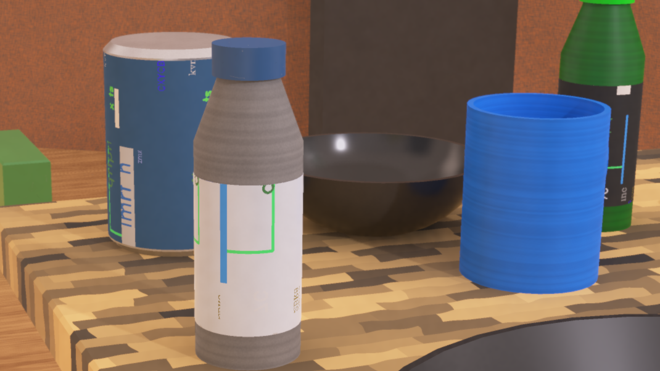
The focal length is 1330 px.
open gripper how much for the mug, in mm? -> 68 mm
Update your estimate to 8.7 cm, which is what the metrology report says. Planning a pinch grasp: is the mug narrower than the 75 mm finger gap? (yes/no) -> no
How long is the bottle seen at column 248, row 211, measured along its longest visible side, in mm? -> 175 mm
